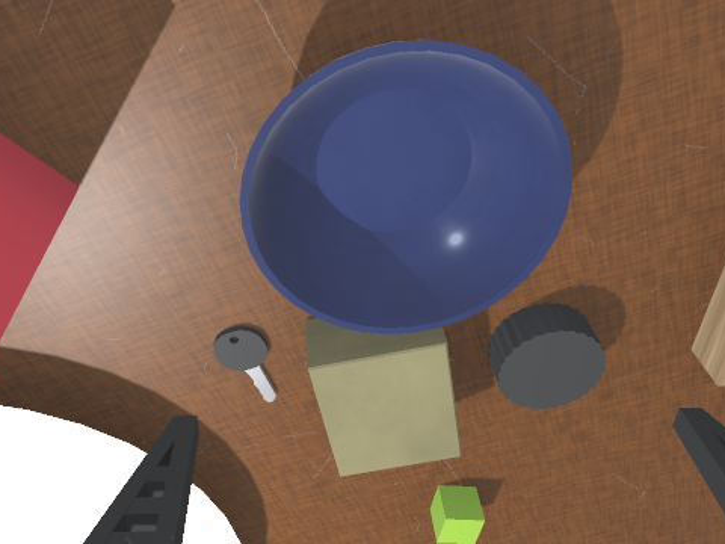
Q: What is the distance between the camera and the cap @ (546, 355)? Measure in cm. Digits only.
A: 28.6
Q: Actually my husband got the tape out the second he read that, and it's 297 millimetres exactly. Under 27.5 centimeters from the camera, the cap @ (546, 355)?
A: no
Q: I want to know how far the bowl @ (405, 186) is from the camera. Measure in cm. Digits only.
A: 25.9
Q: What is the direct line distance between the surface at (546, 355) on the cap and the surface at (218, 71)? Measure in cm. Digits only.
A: 17.8
